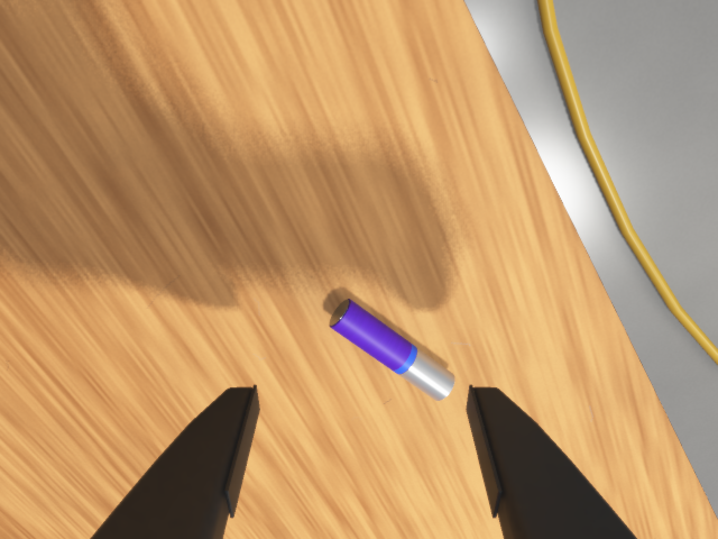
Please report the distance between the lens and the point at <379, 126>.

12.8 cm.

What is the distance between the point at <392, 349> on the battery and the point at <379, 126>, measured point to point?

6.5 cm.

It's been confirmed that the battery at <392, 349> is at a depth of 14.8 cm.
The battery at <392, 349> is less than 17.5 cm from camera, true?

Yep.

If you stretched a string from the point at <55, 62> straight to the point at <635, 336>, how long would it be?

18.2 cm.

